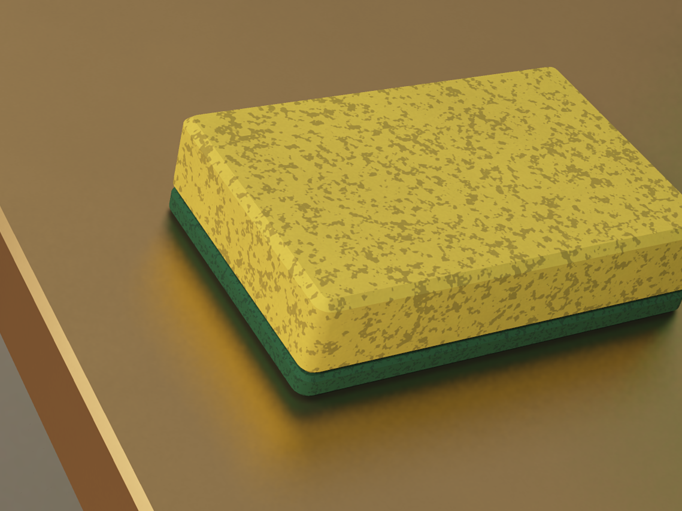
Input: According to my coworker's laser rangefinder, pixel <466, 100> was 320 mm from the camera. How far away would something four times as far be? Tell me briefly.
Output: Going by the figure you gave, it's 1280 mm.
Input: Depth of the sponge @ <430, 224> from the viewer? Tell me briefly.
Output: The range from the camera to the sponge @ <430, 224> is 287 mm.
